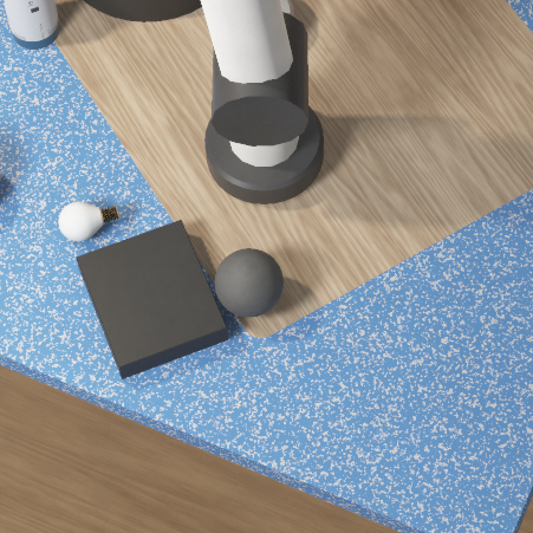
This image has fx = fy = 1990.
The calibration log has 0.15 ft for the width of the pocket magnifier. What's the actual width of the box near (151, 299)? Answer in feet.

0.4 ft

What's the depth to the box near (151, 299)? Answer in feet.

6.2 ft

